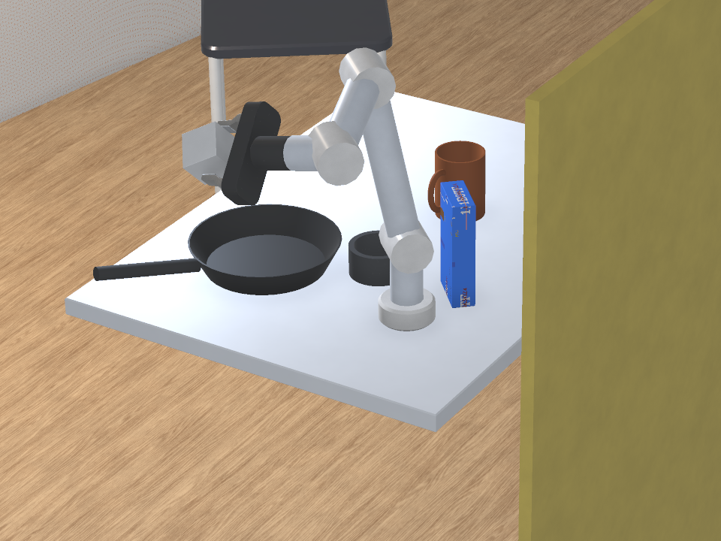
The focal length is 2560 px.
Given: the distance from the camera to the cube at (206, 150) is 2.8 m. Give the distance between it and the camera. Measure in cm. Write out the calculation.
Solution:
Distance from the camera = 280.0 cm (from the question)
No estimate is needed, so the answer is 280.0 cm.
